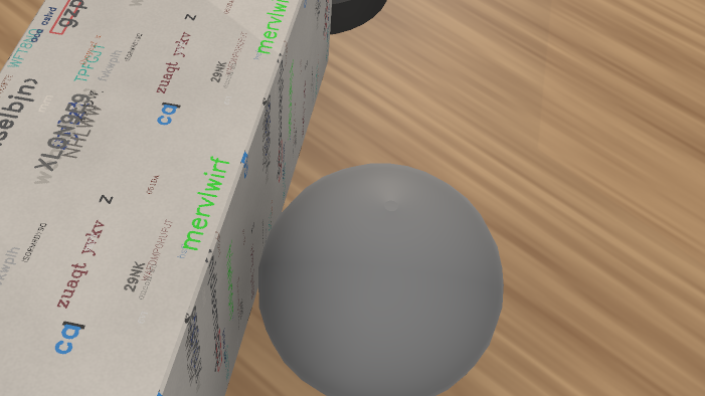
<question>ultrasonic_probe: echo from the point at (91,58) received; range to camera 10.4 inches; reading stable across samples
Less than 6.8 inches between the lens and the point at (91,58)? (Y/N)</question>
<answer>N.</answer>
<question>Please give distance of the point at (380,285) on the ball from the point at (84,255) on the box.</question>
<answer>2.7 inches.</answer>
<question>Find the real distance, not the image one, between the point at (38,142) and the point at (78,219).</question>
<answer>1.1 inches.</answer>
